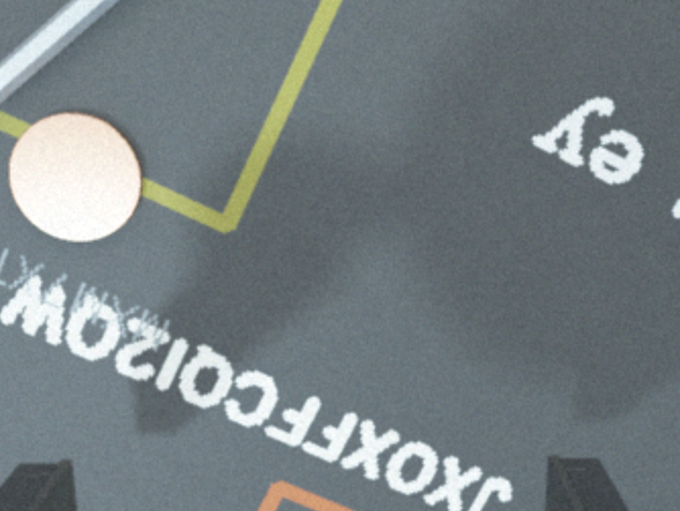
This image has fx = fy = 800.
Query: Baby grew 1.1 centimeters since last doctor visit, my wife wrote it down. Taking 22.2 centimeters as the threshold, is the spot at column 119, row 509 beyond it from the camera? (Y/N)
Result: N.
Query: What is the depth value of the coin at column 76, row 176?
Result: 13.6 centimeters.
